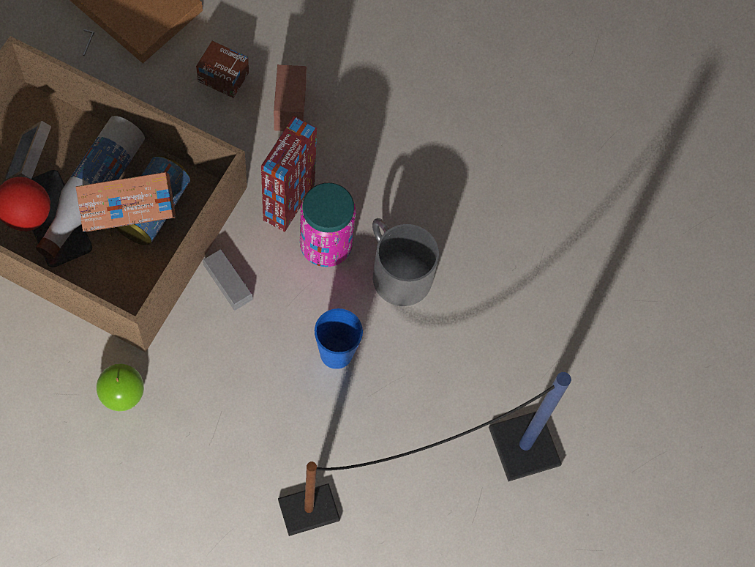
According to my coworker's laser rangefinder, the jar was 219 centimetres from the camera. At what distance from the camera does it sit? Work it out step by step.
Distance from the camera ≈ 219.0 cm (your figure)
Answer: 219.0 cm
